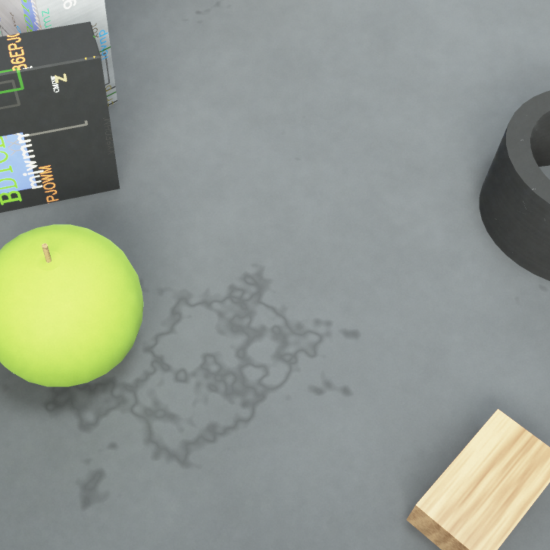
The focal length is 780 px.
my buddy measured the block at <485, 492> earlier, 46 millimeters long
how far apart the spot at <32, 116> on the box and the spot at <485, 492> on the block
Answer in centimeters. 19.6
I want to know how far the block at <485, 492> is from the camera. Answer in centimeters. 23.3
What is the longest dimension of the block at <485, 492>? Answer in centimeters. 4.6
